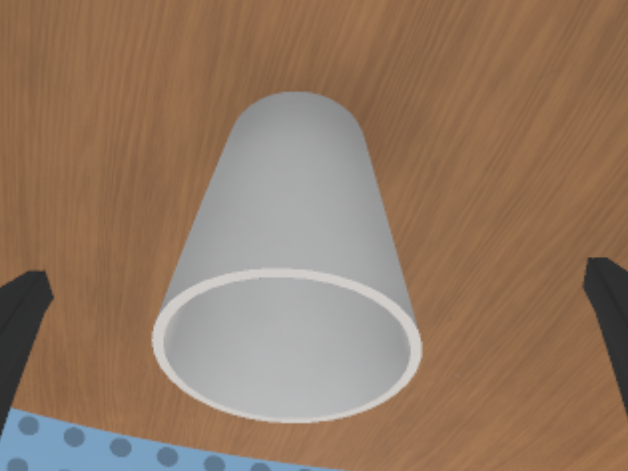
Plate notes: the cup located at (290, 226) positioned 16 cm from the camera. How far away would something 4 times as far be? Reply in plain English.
Going by the figure you gave, it's 64 cm.
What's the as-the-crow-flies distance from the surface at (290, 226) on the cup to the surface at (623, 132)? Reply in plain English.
Straight line: 15.2 cm.
